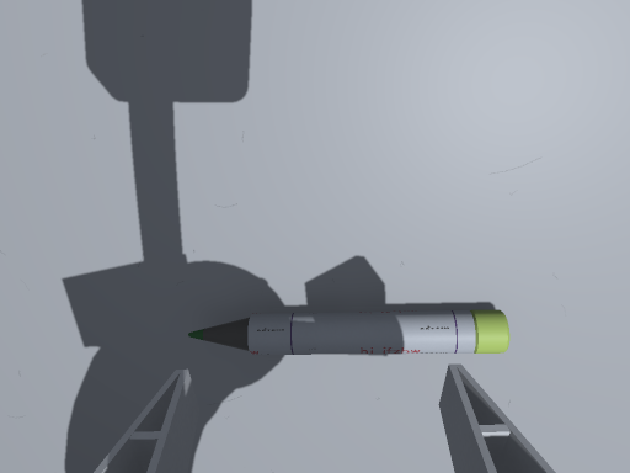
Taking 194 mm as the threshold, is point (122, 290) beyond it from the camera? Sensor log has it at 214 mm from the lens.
yes
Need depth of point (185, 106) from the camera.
Depth: 181 mm.
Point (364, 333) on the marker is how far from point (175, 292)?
I get 92 mm.
